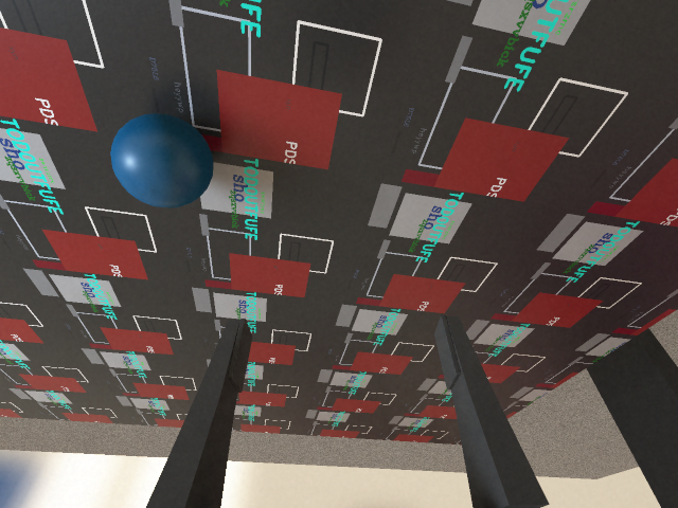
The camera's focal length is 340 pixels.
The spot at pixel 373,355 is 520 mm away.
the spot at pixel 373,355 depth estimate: 520 mm
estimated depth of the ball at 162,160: 217 mm
